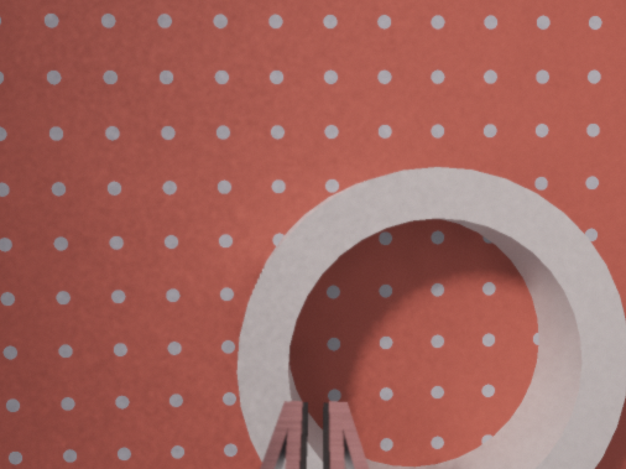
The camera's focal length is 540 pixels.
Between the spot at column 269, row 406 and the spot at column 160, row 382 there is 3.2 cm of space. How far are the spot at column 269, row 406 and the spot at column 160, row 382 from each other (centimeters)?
3.2 cm
